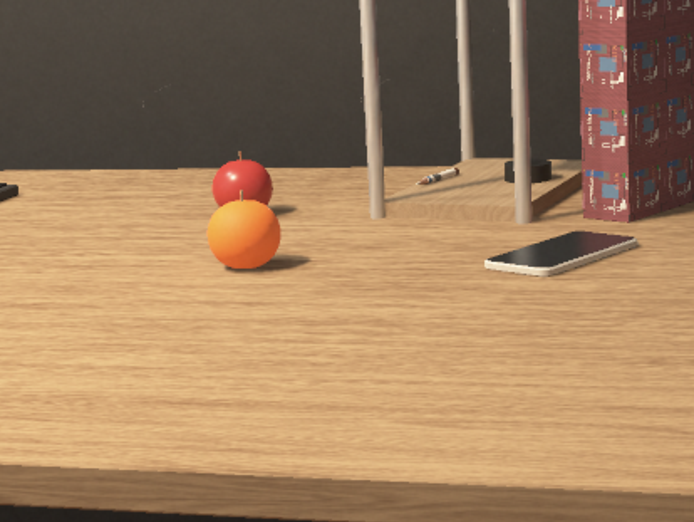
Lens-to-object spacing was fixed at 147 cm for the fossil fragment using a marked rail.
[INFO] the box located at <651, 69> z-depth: 166 cm
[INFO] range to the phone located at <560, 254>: 150 cm
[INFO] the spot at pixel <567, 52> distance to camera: 219 cm
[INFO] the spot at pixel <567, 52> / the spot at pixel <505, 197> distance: 51 cm
